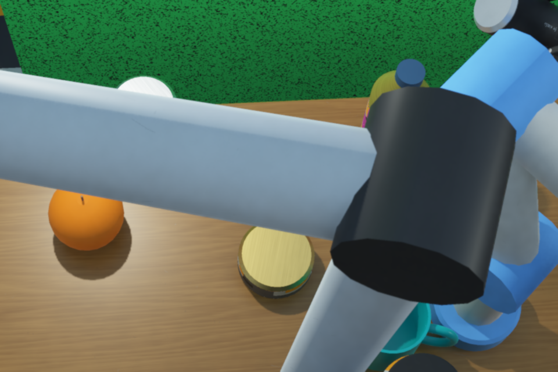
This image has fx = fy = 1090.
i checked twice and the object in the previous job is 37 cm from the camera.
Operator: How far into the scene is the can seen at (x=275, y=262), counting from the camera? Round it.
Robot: 120 cm from the camera.
